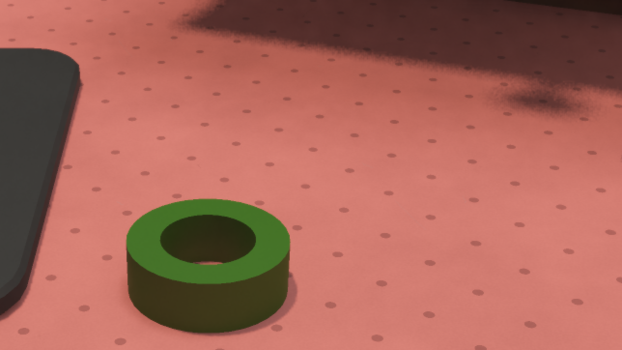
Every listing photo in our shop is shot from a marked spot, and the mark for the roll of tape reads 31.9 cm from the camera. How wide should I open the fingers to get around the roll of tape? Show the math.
Depth ≈ 31.9 cm (given)
Endpoints: (127, 266), (288, 266)
Size in the image = 288 − 127 = 161 px
Focal length ≈ 1140 px
Actual size = depth × size in the image ÷ focal length = 31.9 × 161 ÷ 1140 = 4.5 cm
